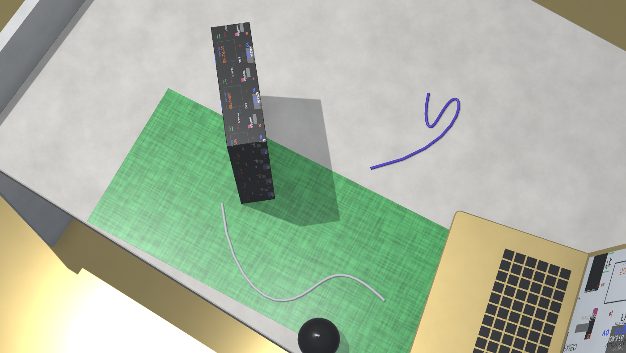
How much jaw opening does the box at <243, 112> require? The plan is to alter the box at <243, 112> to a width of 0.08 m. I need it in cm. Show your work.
Depth: about 160.5 cm
Opposite edges: (222, 116), (262, 110)
Apparent span = sqrt((262 - 222)^2 + (116 - 110)^2) = 40 px
Focal length: about 1130 px
Real span = depth * apparent span / focal length = 160.5 * 40 / 1130 = 5.7 cm
